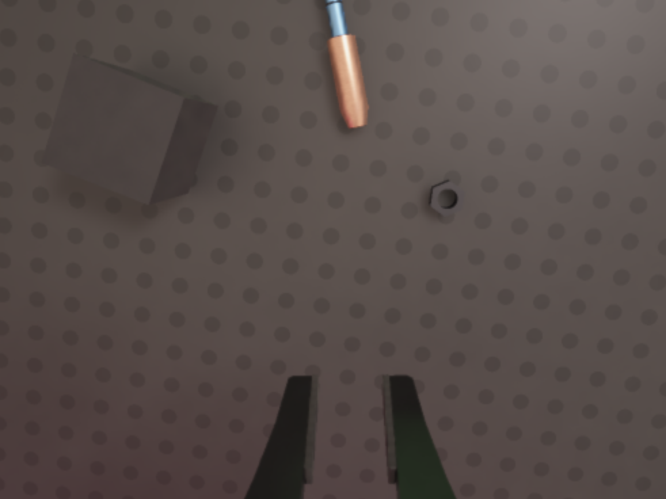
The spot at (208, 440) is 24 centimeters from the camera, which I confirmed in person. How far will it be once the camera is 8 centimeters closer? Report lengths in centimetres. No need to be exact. 16 centimeters
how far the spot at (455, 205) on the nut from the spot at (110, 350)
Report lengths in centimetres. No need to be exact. 16 centimeters
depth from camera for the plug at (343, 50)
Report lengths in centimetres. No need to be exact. 19 centimeters
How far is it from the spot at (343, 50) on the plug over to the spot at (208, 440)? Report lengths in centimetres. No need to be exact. 18 centimeters
